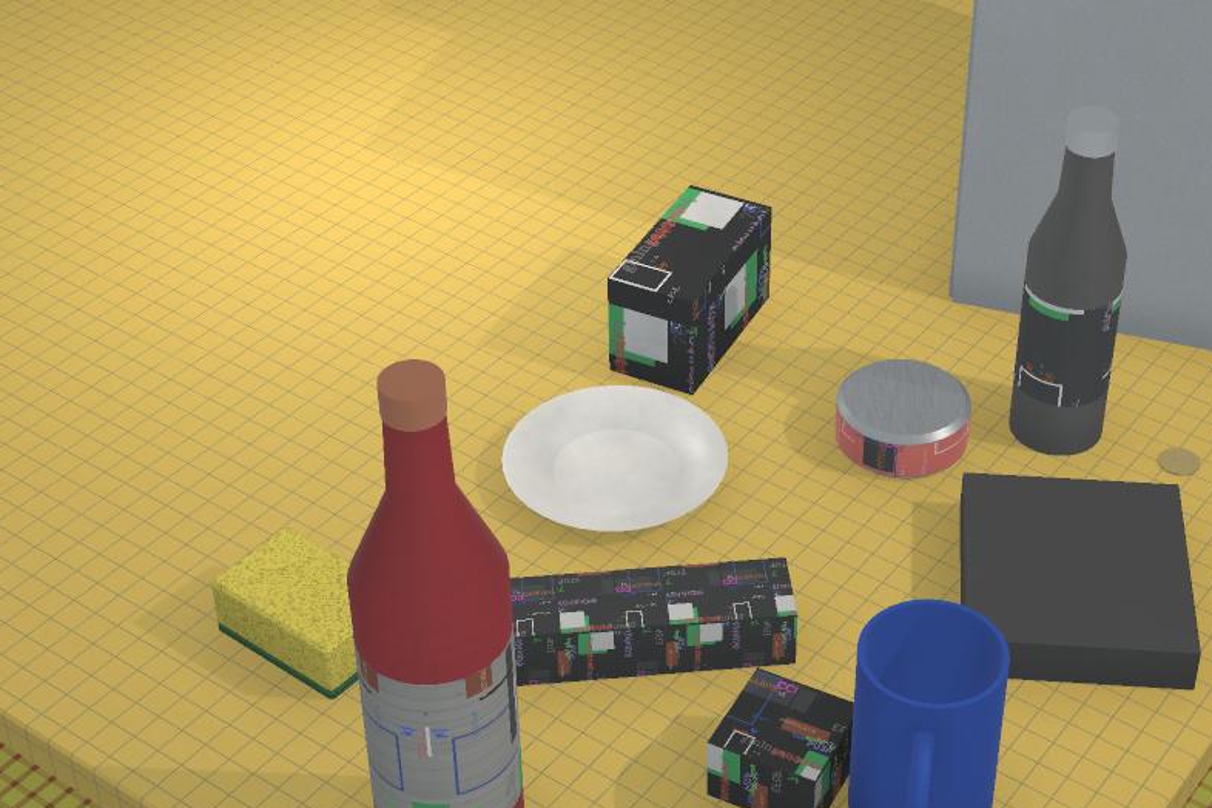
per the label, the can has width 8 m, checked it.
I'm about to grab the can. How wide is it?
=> It looks closer to 8 cm, so I'd double-check that 8 m.
